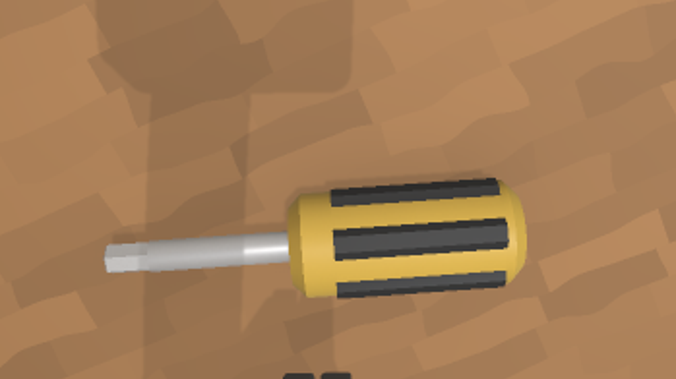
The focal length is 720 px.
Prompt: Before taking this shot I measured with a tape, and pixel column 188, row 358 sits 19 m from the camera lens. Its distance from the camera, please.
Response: 19 m can't be right. It looks like about 19.3 cm.

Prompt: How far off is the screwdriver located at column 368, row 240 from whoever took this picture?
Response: 15.5 cm

